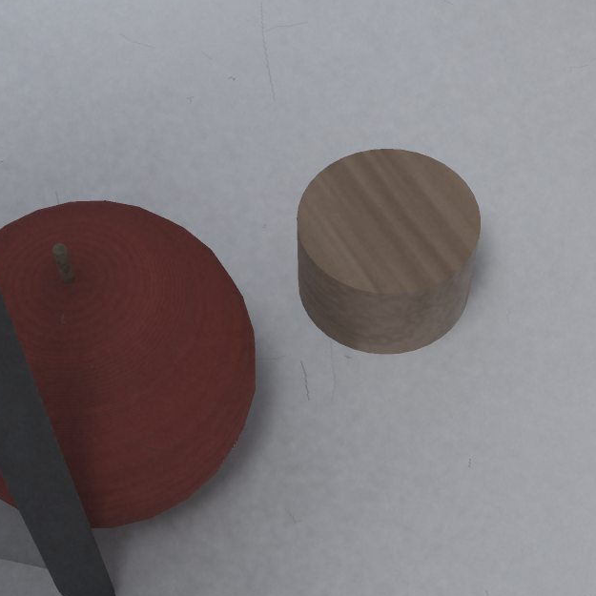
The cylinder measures 4 cm across.
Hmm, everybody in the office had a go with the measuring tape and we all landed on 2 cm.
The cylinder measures 2 cm across.
